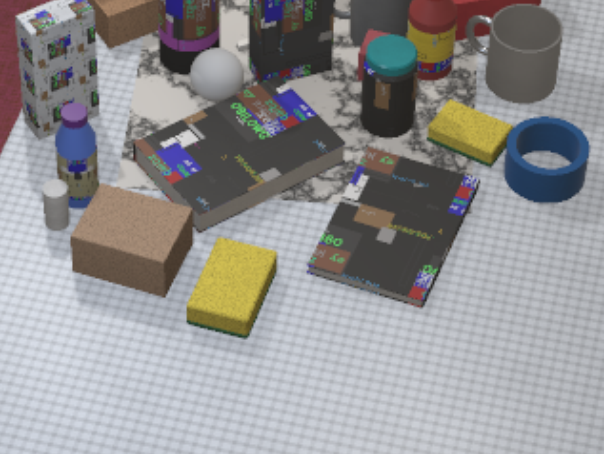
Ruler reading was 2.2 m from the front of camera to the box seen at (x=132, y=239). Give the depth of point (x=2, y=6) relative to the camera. ~3.5 m
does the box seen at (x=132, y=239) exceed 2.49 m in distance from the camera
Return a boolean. false
